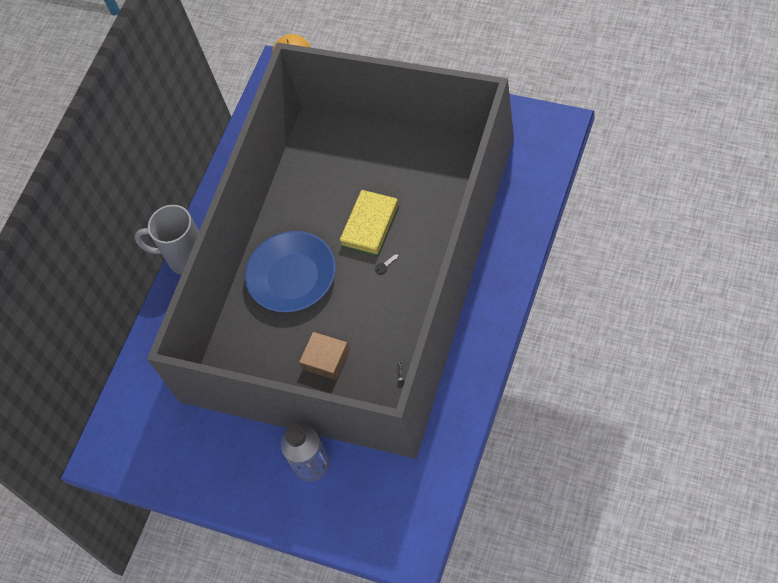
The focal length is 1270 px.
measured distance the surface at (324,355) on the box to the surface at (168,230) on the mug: 0.36 metres.
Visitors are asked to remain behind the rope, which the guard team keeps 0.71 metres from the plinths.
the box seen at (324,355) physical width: 0.07 metres.
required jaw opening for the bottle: 0.06 metres.
